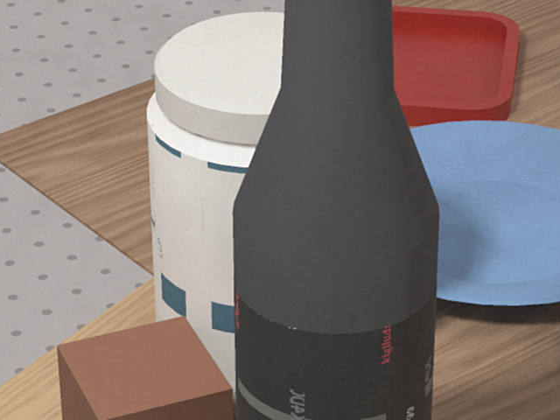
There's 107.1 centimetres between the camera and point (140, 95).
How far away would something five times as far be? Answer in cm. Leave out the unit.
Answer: 535.5
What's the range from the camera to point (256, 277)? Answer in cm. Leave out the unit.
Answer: 67.3
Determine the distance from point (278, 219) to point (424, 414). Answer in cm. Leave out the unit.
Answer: 9.6
